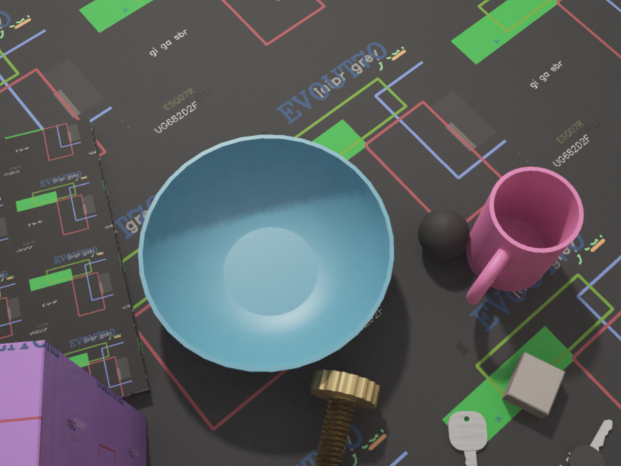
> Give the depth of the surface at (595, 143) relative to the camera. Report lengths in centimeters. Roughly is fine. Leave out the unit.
62
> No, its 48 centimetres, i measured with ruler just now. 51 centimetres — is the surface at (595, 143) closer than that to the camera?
Yes
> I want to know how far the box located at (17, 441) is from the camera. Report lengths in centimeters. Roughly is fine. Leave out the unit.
24
